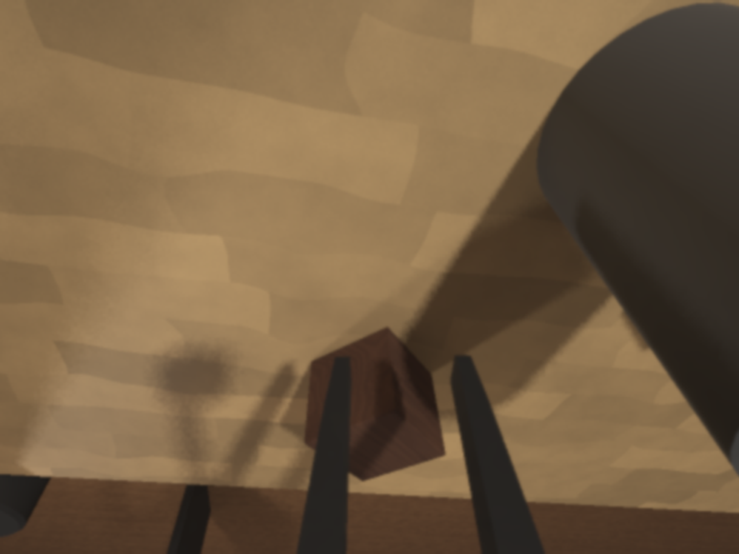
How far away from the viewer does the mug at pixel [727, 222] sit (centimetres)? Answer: 8.3 centimetres
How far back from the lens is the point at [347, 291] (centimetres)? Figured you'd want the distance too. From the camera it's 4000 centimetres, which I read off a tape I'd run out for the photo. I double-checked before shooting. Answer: It looks closer to 20.3 centimetres, so I'd double-check that 4000 centimetres.
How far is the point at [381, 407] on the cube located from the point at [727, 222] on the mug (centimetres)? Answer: 14.1 centimetres
